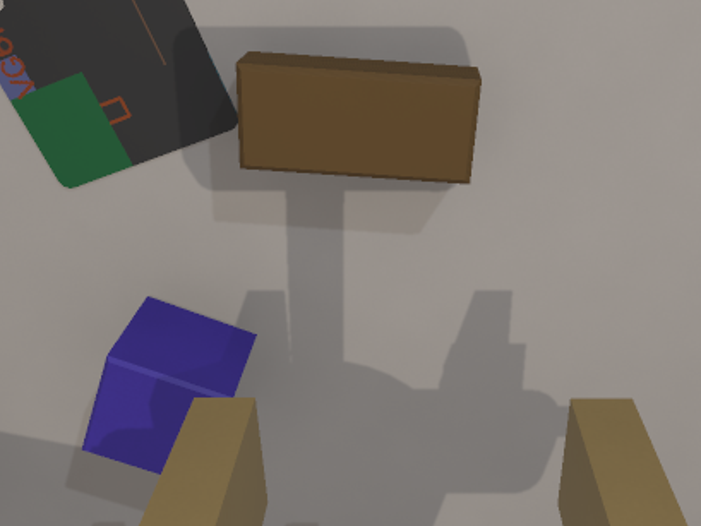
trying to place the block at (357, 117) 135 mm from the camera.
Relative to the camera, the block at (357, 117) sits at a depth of 175 mm.
